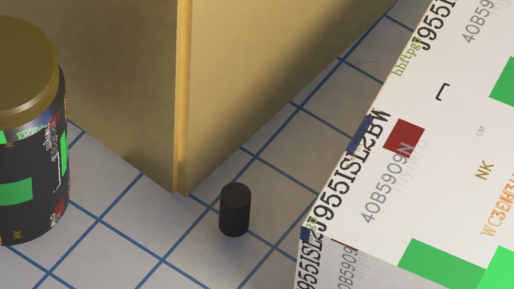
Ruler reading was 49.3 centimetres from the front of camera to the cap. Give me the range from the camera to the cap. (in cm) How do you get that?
Distance = 49.3 cm (as stated)
No estimate is needed, so the answer is 49.3 cm.
